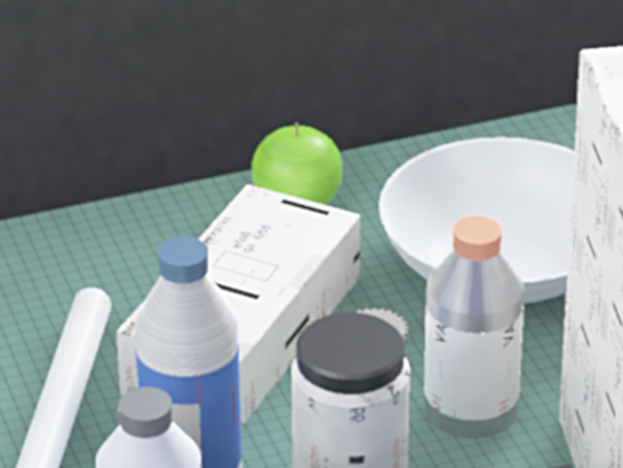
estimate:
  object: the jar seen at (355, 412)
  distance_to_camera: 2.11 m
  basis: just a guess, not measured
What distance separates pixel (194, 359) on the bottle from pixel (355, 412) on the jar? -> ~0.11 m
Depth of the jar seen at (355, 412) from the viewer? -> ~1.56 m
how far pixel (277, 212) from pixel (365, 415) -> ~0.3 m
